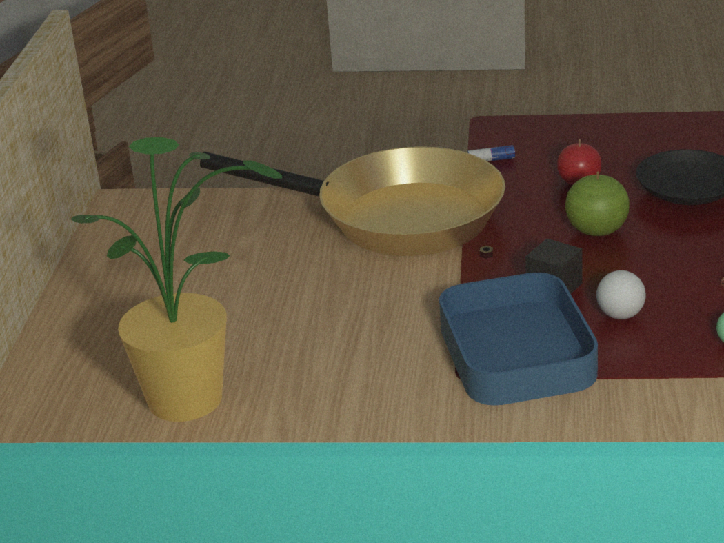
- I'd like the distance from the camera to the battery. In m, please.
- 2.1 meters
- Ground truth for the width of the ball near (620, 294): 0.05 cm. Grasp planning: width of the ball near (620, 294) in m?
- Roughly 0.05 meters. The 0.05 cm figure must have the wrong number or unit.
